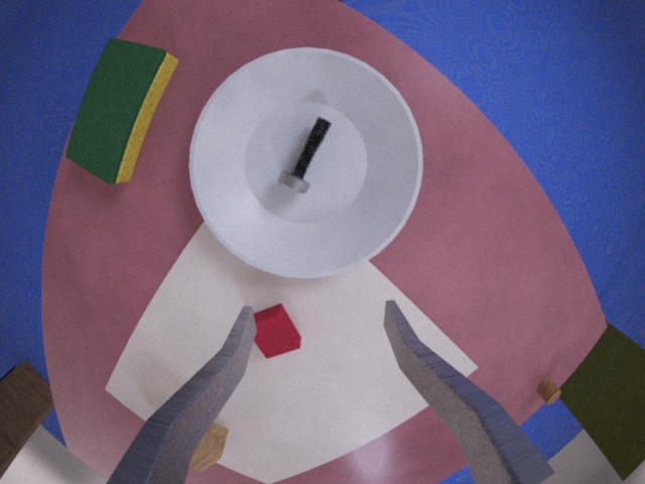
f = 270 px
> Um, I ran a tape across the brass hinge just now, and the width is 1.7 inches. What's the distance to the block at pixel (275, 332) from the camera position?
7.2 inches
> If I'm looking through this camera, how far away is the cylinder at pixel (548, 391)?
8.9 inches
